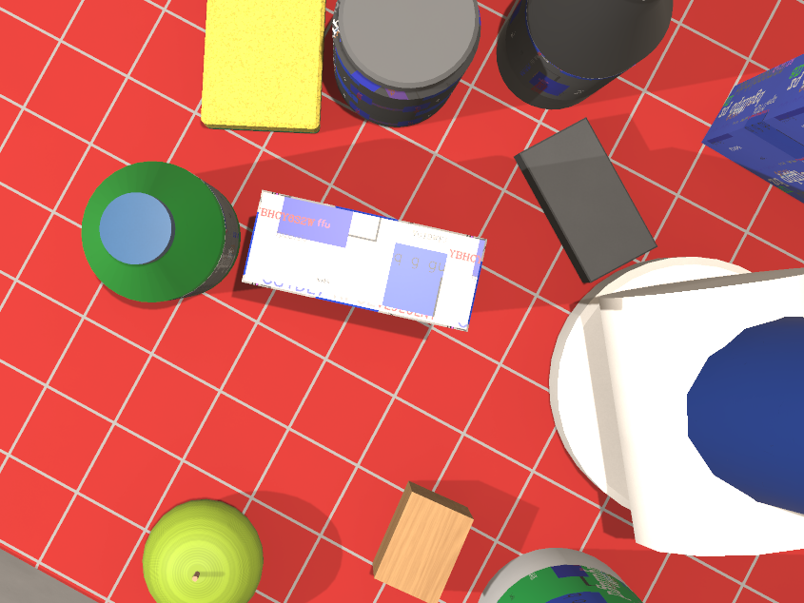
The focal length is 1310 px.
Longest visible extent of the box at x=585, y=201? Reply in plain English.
The longest visible dimension of the box at x=585, y=201 is 75 millimeters.
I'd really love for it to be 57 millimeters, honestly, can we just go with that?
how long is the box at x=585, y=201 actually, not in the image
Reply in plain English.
The span of the box at x=585, y=201 along its longest direction is 75 millimeters.
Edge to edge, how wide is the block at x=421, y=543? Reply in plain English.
The physical width of the block at x=421, y=543 comes out to 37 millimeters.
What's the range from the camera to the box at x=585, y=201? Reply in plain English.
Relative to the camera, the box at x=585, y=201 sits at a depth of 675 millimeters.
